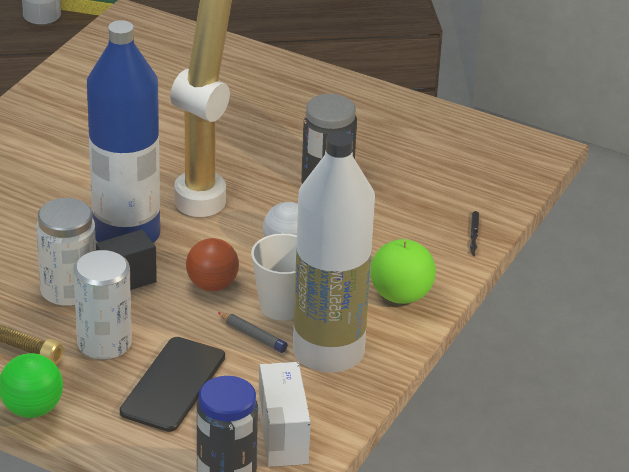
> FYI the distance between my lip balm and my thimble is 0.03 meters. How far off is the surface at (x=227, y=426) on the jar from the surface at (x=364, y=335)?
Approximately 0.29 meters.
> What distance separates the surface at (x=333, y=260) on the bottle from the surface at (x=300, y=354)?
Roughly 0.16 meters.
